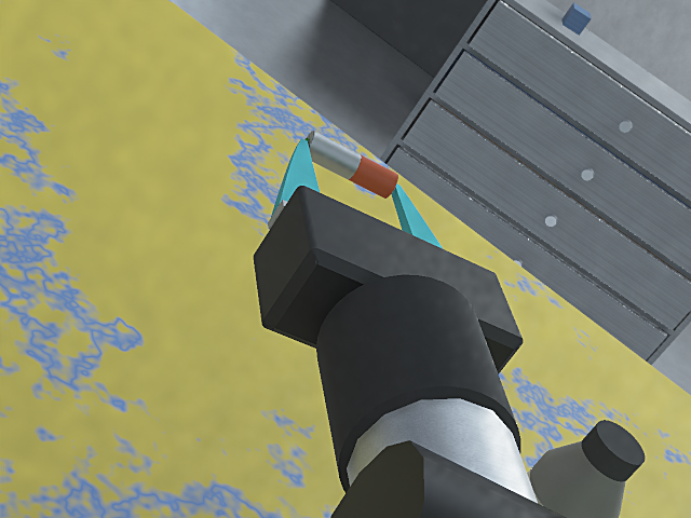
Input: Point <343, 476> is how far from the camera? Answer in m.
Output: 0.46 m
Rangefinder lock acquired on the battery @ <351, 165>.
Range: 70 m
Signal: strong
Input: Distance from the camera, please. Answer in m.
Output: About 0.639 m, going by the photo. Is 70 m a typo?
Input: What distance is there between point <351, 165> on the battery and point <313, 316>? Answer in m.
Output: 0.146 m
